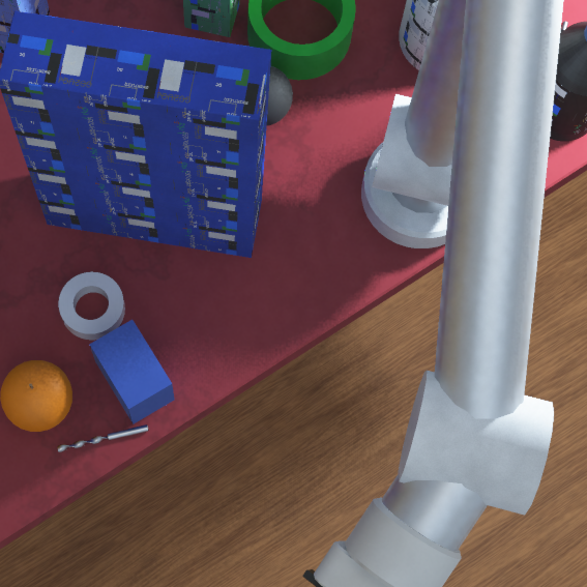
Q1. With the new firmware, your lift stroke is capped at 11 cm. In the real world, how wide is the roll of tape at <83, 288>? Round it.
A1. 6 cm

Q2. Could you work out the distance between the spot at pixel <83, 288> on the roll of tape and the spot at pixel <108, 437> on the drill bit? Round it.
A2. 14 cm

